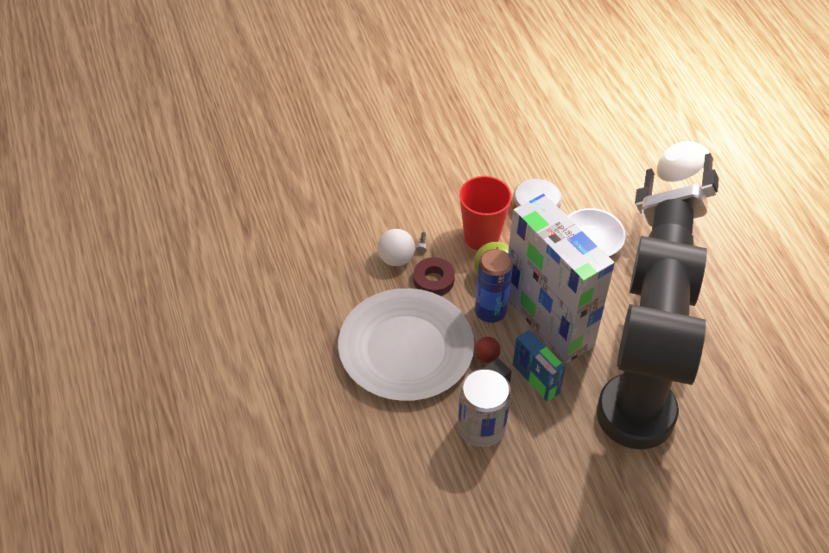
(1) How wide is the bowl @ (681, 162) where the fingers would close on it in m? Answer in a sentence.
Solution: Edge to edge, the bowl @ (681, 162) spans 0.09 metres.
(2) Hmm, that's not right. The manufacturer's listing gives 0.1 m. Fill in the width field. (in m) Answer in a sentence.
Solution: Width-wise, the bowl @ (681, 162) comes in at 0.1 metres.
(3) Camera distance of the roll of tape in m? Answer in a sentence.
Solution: The camera sees the roll of tape at a depth of 2.15 metres.
